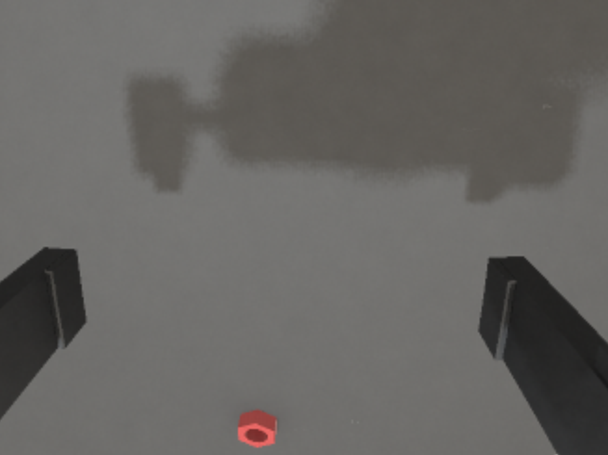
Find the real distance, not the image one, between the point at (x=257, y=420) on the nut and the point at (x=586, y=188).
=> The vector from the point at (x=257, y=420) on the nut to the point at (x=586, y=188) has a length of 19.5 cm.
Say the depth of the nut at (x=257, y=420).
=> The z-distance from the camera to the nut at (x=257, y=420) is 27 cm.
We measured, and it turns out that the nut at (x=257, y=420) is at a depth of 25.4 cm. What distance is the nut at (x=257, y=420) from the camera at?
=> The nut at (x=257, y=420) sits 25.4 cm from the camera.
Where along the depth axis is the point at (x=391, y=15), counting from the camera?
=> In camera coordinates, the point at (x=391, y=15) has a depth of 16.1 cm.
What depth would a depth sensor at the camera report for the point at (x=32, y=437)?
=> The point at (x=32, y=437) sits 30.3 cm from the camera.
